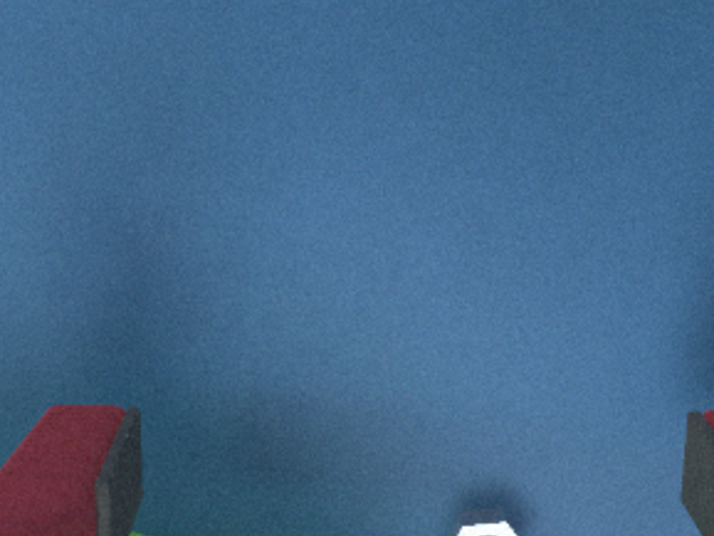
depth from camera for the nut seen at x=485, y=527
7.1 inches
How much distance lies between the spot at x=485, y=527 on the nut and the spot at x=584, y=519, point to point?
0.6 inches
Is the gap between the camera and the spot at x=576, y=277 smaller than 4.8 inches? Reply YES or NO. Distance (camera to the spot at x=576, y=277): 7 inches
NO
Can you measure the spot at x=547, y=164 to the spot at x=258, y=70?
1.5 inches
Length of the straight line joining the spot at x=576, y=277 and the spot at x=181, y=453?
2.2 inches
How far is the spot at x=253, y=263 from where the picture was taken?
7 inches
